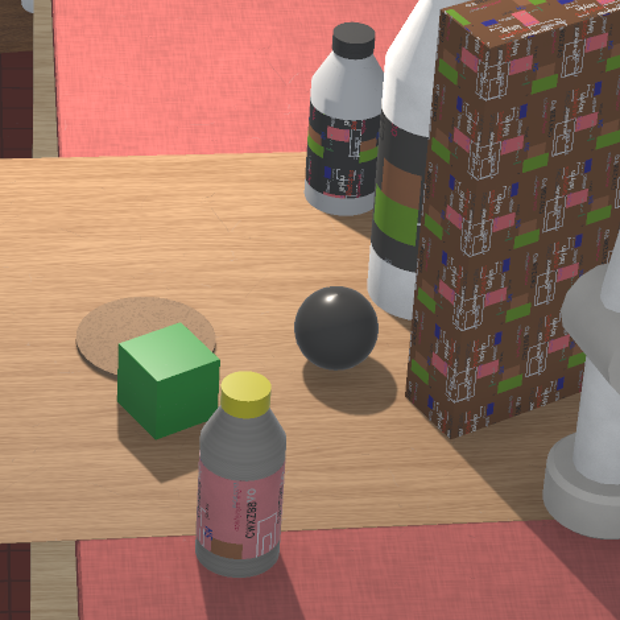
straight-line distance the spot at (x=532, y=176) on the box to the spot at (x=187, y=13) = 59 centimetres
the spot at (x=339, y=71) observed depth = 220 centimetres
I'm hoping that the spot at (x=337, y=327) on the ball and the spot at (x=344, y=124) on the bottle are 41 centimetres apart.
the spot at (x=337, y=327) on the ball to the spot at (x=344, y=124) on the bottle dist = 20 centimetres
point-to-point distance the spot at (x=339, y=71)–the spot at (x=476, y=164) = 30 centimetres
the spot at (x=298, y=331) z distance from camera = 208 centimetres
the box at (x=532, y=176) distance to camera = 195 centimetres
